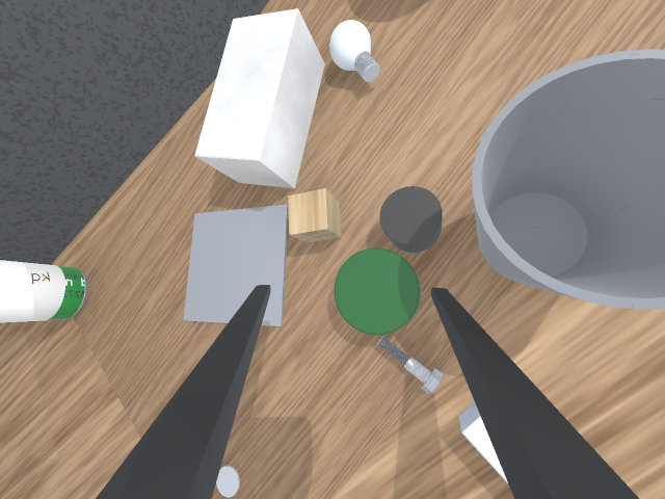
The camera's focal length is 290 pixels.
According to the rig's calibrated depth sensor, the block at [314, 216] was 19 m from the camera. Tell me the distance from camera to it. That 19 m doesn't fit this picture. I'd estimate 18.7 cm.
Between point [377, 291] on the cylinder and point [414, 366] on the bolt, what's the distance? around 4.8 cm
